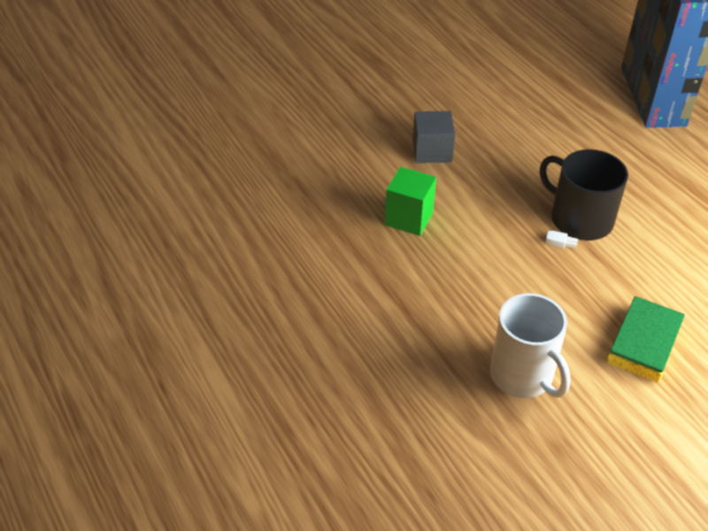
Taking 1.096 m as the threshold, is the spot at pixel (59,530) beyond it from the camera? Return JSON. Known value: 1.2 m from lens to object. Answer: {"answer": true}
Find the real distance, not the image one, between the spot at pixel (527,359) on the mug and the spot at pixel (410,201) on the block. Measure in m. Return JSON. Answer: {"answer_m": 0.348}
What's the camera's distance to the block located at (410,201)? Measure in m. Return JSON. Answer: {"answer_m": 1.507}
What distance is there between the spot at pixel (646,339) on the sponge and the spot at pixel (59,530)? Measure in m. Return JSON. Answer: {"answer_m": 0.823}
